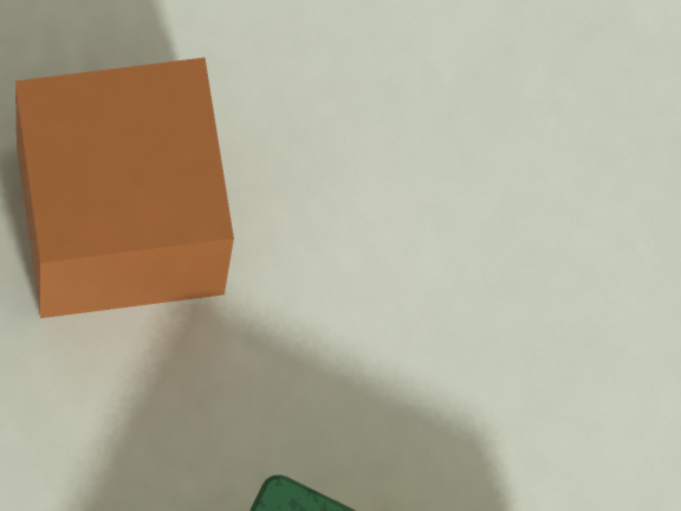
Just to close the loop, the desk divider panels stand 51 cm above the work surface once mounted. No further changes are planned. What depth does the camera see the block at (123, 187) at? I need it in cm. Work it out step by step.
Actual size ≈ 3.7 cm
Edge pixels: (23, 200), (223, 174)
Apparent size = √((223 - 23)² + (200 - 174)²) = 202 px
Focal length ≈ 3470 px
Distance from the camera = focal length · actual size / apparent size = 3470 · 3.7 / 202 = 63.6 cm
